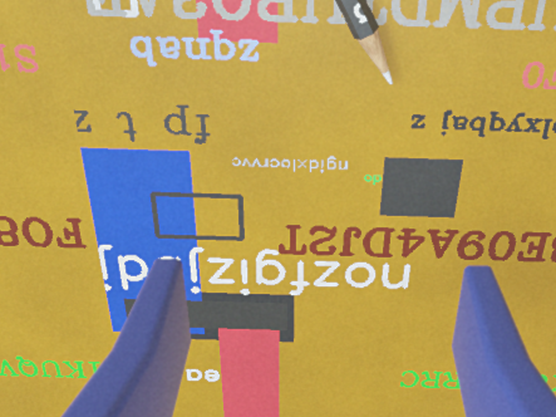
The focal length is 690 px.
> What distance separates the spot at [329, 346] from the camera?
About 27.9 cm
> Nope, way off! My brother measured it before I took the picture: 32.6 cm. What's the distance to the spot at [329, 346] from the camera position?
32.6 cm
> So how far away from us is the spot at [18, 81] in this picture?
About 25.9 cm
